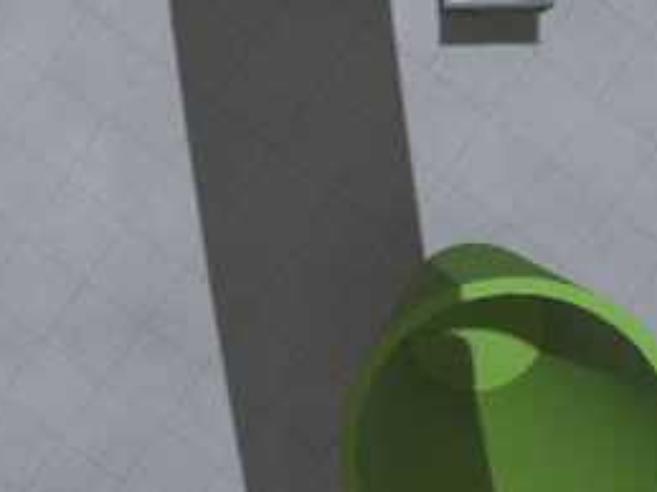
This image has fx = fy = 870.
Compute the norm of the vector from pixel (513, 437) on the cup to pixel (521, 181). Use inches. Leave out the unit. 2.8
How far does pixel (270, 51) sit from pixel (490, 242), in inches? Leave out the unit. 3.3
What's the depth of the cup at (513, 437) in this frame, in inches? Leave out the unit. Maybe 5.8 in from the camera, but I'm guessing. 8.9
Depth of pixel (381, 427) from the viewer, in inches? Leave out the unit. 7.7
